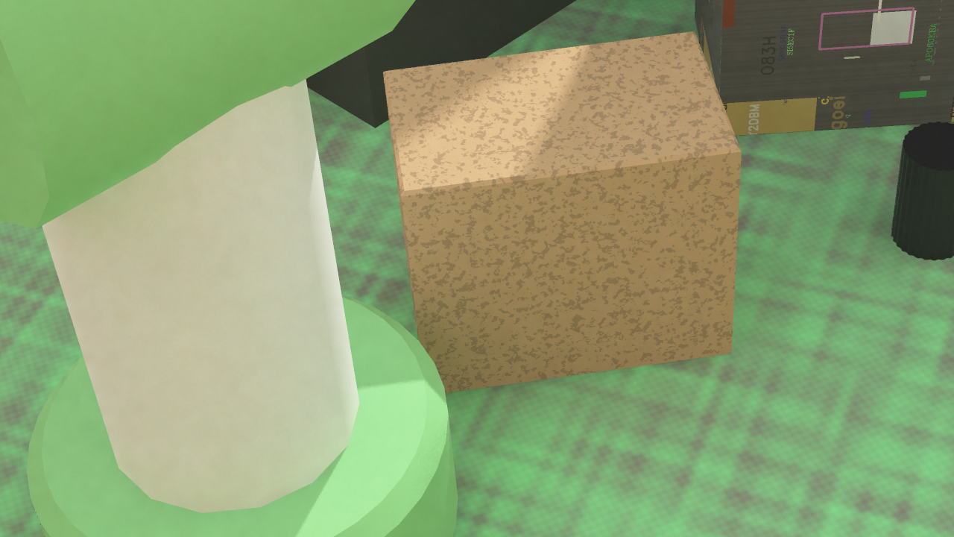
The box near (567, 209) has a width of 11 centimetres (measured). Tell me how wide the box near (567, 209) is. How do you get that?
Real size ≈ 11.0 cm (as stated)
No estimate is needed, so the answer is 11.0 cm.
